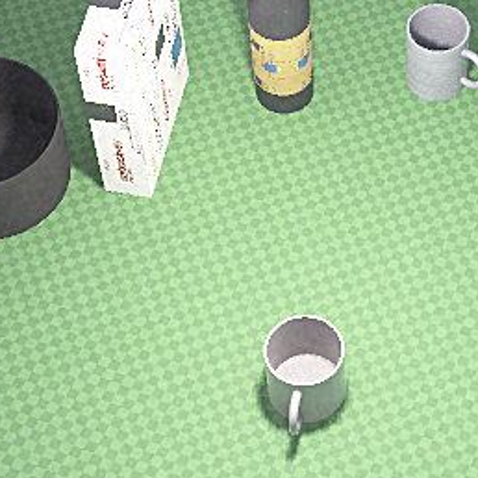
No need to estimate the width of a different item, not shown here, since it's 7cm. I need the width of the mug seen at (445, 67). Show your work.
Distance: about 232.8 cm
Edges: (406, 64), (468, 40)
Apparent size = sqrt((468 - 406)^2 + (64 - 40)^2) = 66 px
Focal length: about 1840 px
Physical size = distance * apparent size / focal length = 232.8 * 66 / 1840 = 8.4 cm
